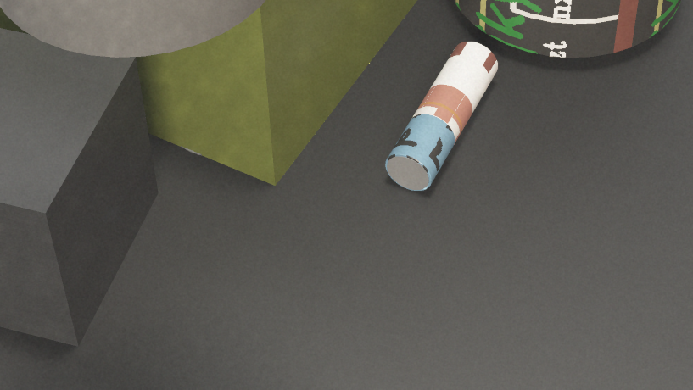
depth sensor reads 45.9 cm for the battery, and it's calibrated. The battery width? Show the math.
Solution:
Distance from the camera ≈ 45.9 cm (your figure)
Edge pixels: (422, 103), (462, 128)
Size in the image = √((462 - 422)² + (128 - 103)²) = 47 px
Focal length ≈ 1600 px
Actual size = distance from the camera × size in the image / focal length = 45.9 × 47 / 1600 = 1.3 cm
